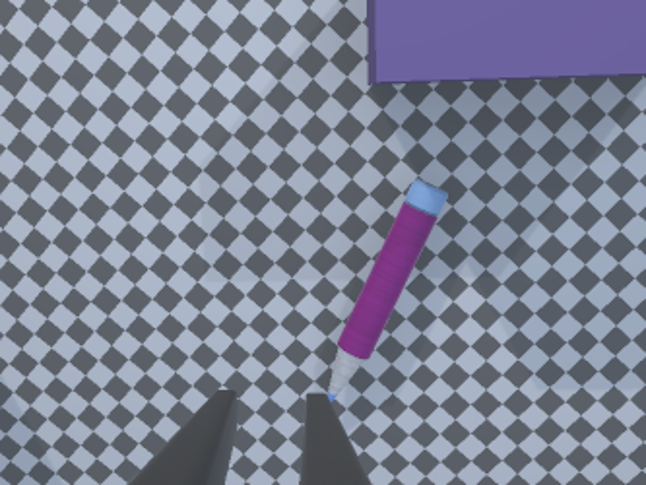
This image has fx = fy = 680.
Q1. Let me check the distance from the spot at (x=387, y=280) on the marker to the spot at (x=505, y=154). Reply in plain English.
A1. The distance is about 6.1 cm.

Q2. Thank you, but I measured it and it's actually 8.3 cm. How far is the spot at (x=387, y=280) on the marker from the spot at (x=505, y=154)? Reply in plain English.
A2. That's given as 8.3 cm.

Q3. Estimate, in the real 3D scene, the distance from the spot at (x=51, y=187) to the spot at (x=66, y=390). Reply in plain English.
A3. Straight line: 10.9 cm.

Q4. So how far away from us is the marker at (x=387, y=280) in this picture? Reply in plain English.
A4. 32.6 cm from the camera.

